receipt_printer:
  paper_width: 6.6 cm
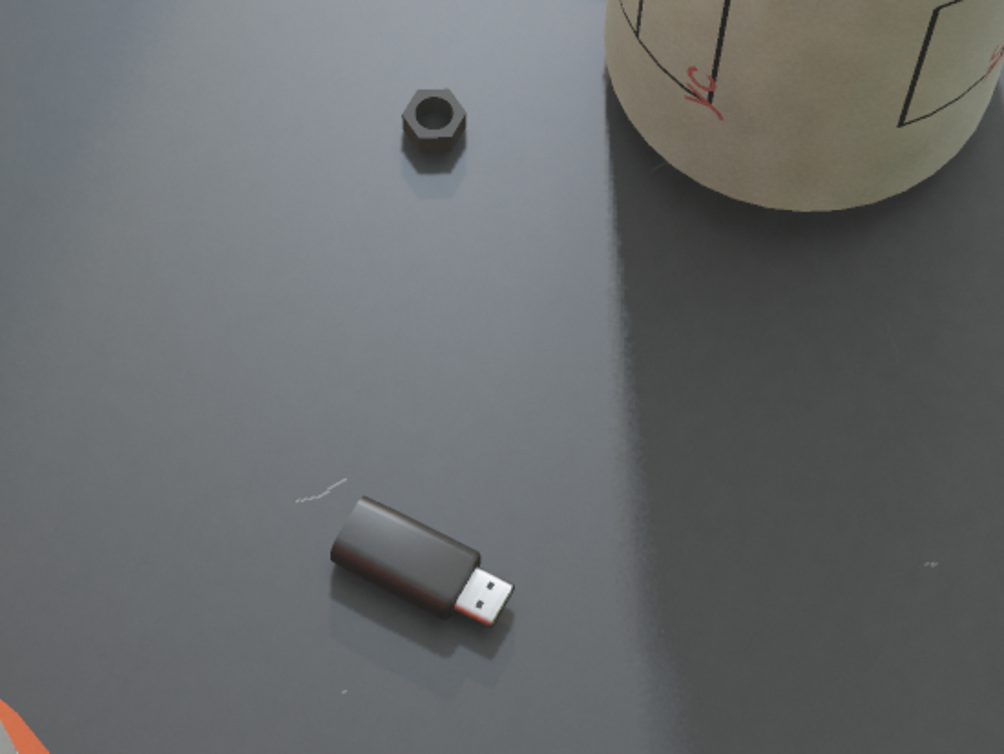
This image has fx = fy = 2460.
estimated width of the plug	1.2 cm
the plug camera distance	38.8 cm
